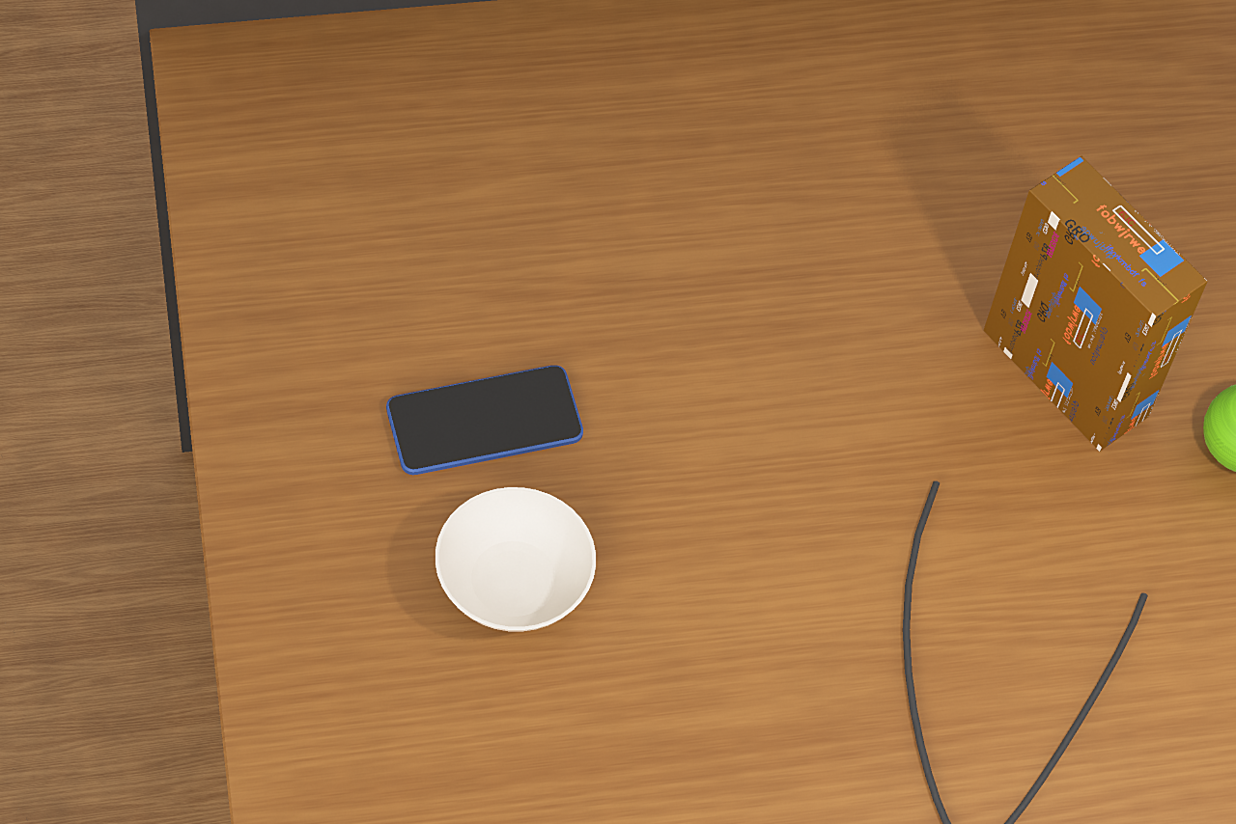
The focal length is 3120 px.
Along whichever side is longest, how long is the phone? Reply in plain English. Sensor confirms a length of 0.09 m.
0.09 m end to end.
